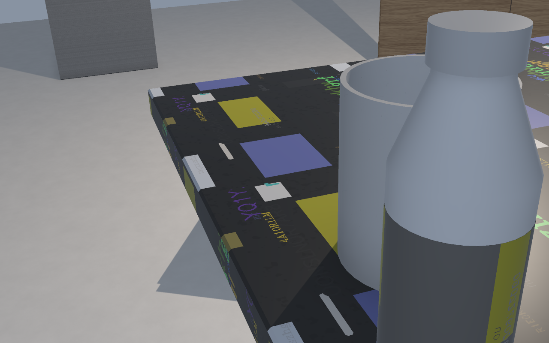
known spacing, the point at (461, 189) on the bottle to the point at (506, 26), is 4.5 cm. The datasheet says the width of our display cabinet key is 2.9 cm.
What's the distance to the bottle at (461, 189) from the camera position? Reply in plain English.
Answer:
It's 16.7 cm away.
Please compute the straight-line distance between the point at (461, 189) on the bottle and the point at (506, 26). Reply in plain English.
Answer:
No need to estimate: it's 4.5 cm.
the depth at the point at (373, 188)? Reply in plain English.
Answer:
27.5 cm from the camera.
